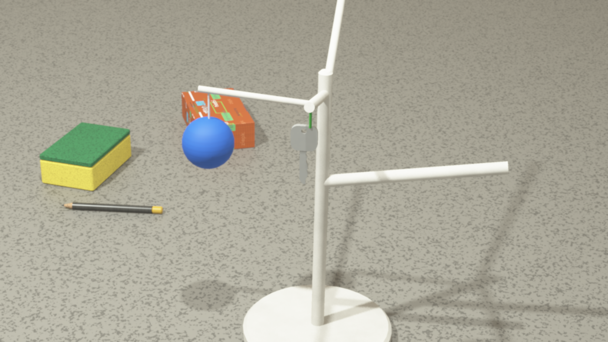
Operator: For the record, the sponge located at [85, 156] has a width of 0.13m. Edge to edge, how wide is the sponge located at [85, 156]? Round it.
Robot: 0.13m
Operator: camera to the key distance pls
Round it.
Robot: around 1m
